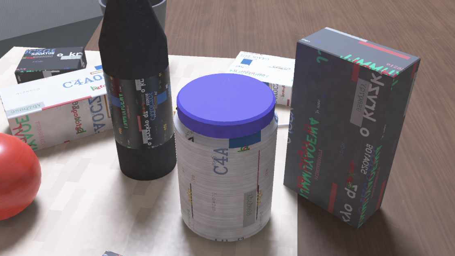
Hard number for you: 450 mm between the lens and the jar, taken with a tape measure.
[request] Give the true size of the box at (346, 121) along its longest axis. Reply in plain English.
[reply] 205 mm end to end.
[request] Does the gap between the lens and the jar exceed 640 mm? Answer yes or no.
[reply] no
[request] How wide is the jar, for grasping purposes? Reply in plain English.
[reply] 103 mm
